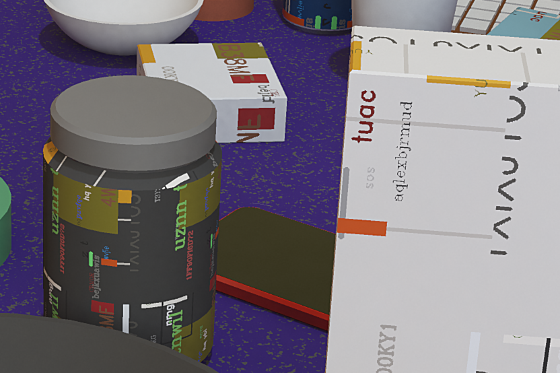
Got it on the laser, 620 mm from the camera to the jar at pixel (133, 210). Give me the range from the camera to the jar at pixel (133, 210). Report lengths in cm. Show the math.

Depth = 62.0 cm, as given
No estimate is needed, so the answer is 62.0 cm.
